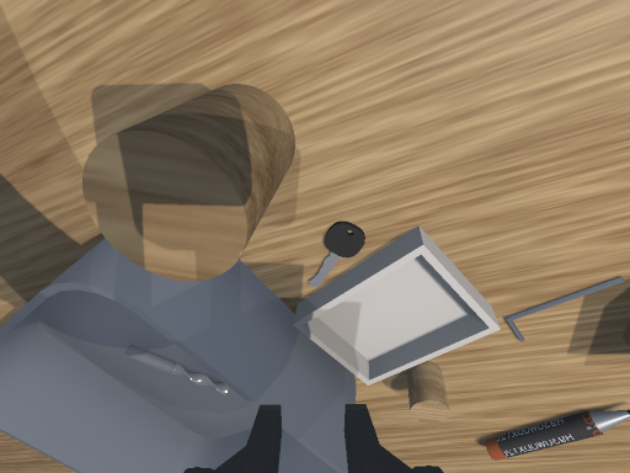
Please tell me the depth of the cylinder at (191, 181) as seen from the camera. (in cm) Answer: 10.7 cm
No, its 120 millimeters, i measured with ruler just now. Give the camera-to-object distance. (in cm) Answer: 12 cm
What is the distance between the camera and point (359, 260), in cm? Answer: 24.7 cm
